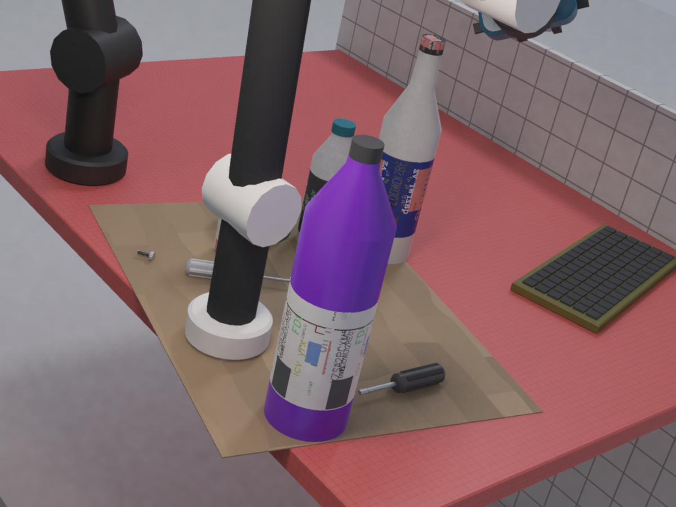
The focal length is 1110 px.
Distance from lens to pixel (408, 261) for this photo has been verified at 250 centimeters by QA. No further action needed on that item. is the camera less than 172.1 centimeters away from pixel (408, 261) No
